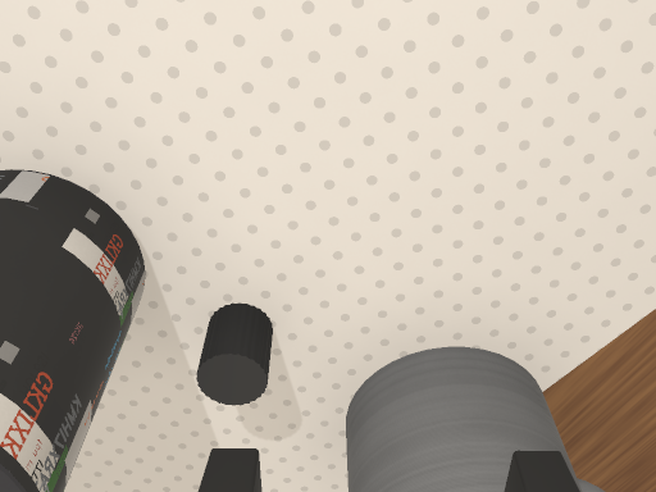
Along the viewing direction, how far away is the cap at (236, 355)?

8.6in.

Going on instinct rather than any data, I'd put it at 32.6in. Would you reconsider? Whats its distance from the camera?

8.6in.

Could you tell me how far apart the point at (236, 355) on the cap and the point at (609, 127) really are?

5.7in.

